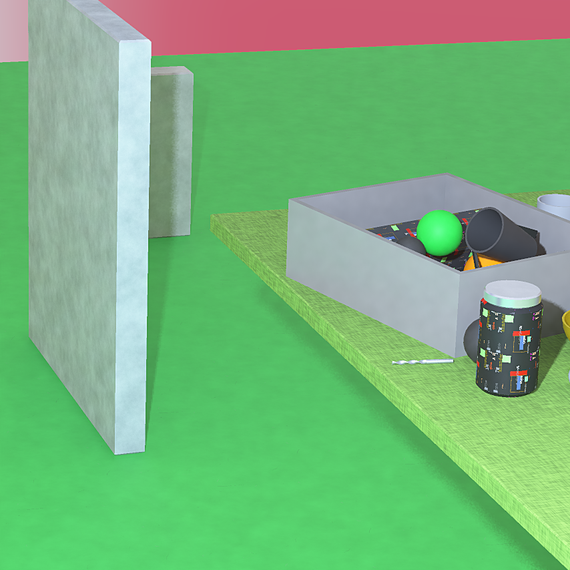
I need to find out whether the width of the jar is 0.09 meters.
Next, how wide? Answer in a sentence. The physical width of the jar comes out to 0.08 meters.
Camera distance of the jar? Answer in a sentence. The depth of the jar is 3 meters.
